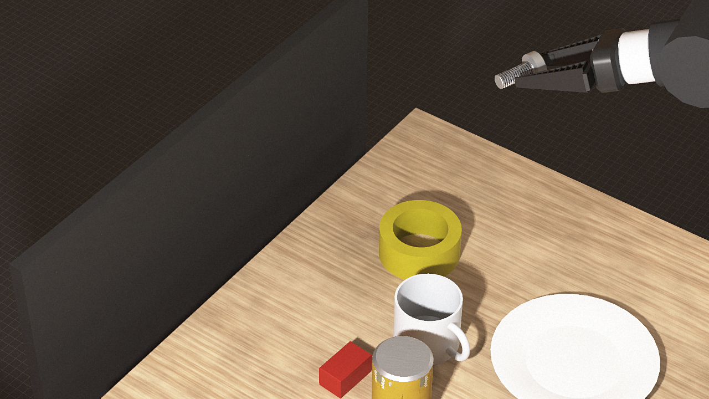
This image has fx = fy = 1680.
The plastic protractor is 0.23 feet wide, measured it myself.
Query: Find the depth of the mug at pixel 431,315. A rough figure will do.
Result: Roughly 7 feet.
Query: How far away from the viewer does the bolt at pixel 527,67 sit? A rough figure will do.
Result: Its depth is about 7 feet.
